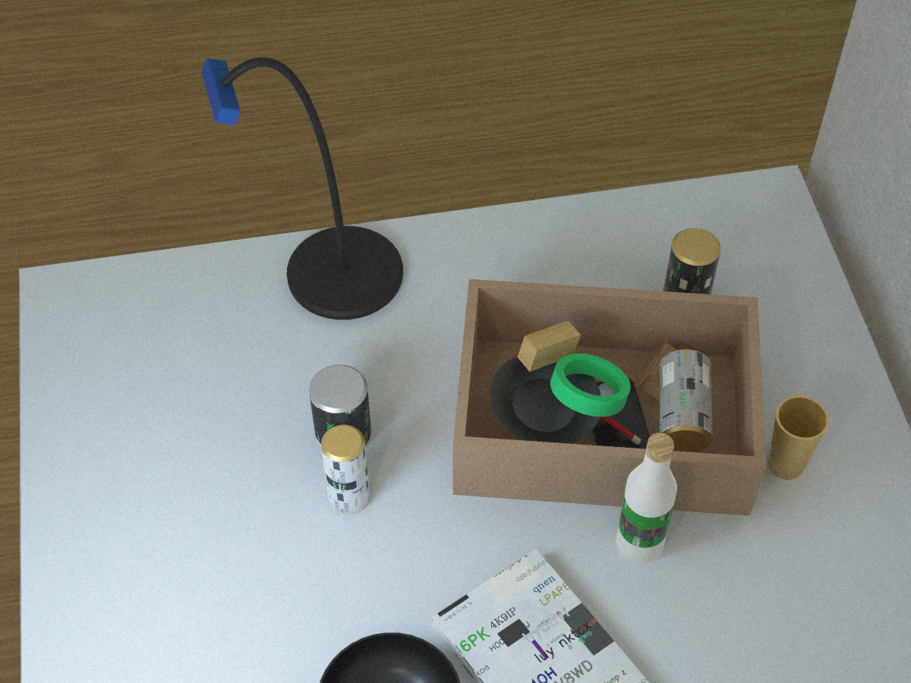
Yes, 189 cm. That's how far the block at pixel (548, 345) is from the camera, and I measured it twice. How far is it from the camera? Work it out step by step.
Depth ≈ 189.0 cm (from the question)
There's nothing to calculate: the depth is 189.0 cm.
